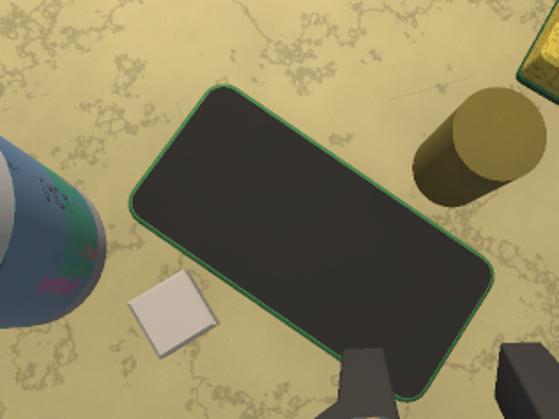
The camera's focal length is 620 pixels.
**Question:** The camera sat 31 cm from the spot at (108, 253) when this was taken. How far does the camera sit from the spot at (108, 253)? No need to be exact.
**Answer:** 31 cm

